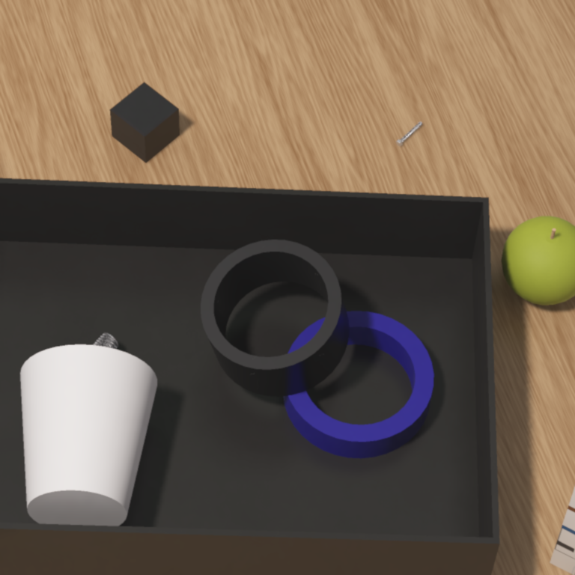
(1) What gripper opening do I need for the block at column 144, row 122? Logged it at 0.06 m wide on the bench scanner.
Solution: 0.06 m
